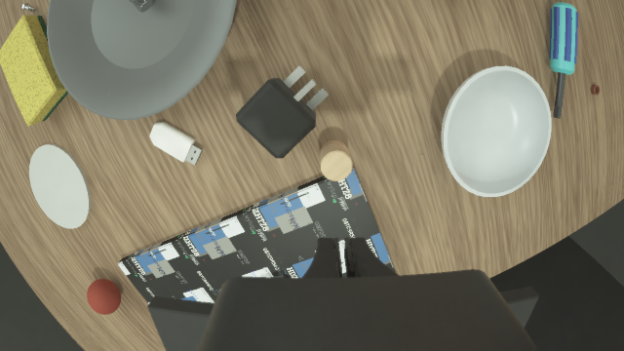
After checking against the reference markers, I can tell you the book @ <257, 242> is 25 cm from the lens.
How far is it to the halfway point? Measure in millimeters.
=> 125 millimetres
